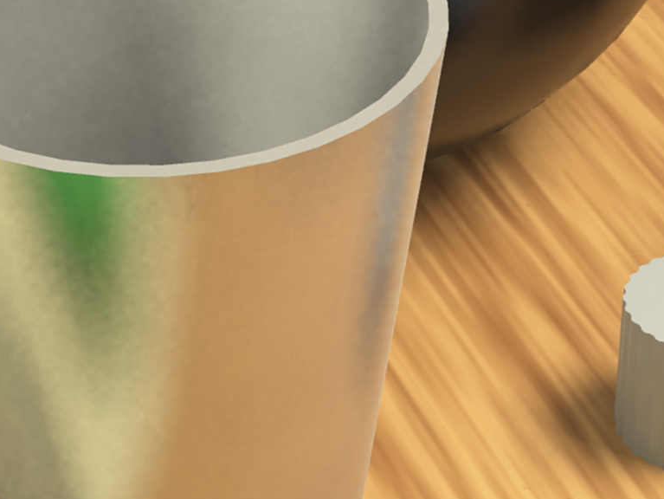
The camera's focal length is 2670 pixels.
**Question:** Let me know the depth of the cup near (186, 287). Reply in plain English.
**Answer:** That's 15.6 inches.

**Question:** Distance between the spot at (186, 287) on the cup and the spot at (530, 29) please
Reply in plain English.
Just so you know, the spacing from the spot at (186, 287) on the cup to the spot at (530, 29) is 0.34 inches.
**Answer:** That 0.34 inches doesn't fit this picture. I'd estimate 4.8 inches.

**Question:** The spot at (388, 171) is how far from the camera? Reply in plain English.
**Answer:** Somewhere near 16 inches.

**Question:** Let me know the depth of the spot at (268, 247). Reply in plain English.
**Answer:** It's roughly 15.6 inches from the lens.

